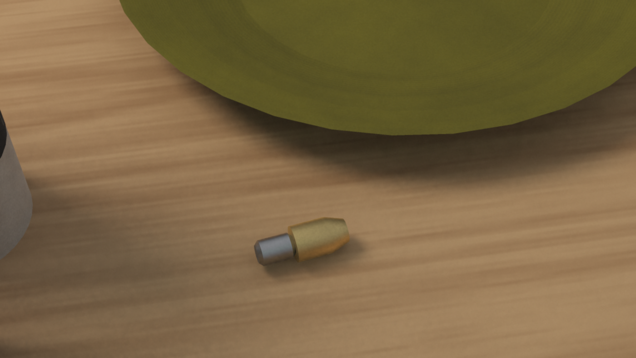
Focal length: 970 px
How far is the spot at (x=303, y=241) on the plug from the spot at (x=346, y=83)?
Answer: Straight line: 88 millimeters.
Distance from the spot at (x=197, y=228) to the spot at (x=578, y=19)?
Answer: Estimated: 196 millimeters.
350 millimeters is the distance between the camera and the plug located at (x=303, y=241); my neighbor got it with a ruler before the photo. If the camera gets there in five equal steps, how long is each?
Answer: That would be 70 millimeters.
